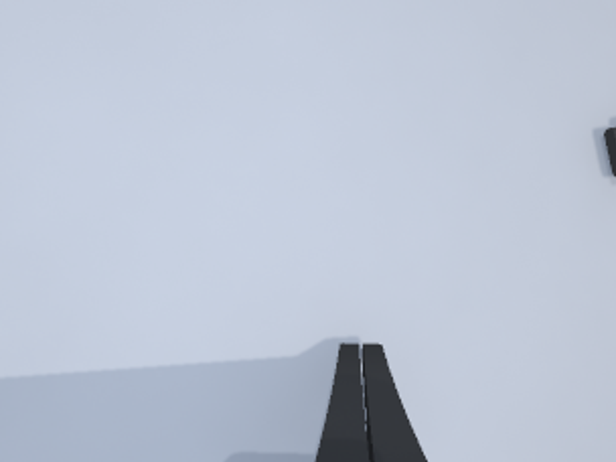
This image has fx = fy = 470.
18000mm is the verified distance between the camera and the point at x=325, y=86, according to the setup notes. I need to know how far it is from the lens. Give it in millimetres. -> That 18000mm doesn't fit this picture. I'd estimate 145mm.
